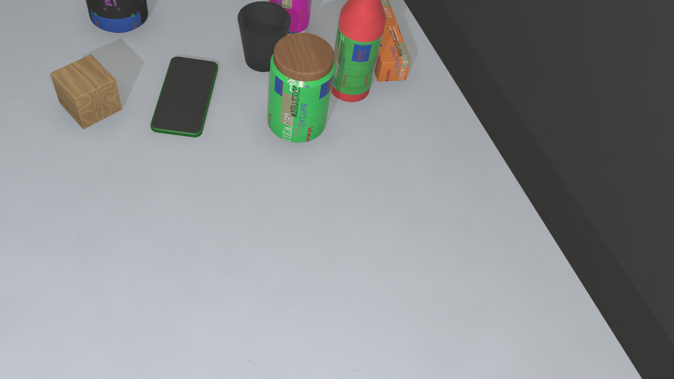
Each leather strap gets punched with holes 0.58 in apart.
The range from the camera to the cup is 38 in.
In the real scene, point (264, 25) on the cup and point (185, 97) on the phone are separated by 6.4 in, point to point.
